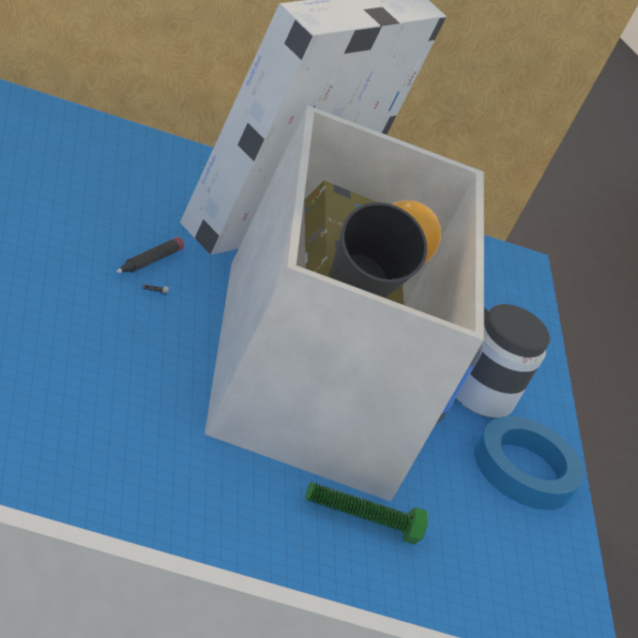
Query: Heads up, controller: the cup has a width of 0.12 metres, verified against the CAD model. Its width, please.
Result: 0.12 metres
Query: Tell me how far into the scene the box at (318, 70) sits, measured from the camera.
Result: Approx. 3.27 metres
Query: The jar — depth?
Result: Approx. 3.29 metres
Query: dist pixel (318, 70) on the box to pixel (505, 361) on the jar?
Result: Approx. 0.49 metres
